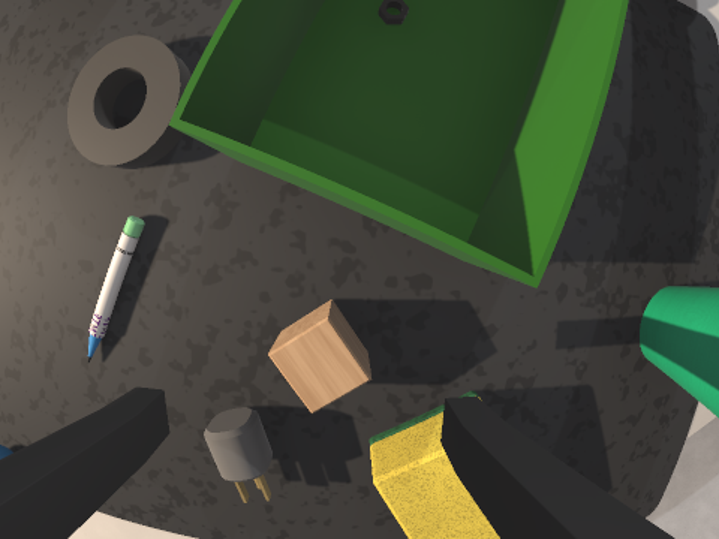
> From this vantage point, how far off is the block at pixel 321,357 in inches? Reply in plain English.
Around 6.1 inches.
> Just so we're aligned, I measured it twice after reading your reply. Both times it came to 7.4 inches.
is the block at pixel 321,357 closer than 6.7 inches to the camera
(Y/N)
N
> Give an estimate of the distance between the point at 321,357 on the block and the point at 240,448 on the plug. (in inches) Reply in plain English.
It comes to 3 inches.
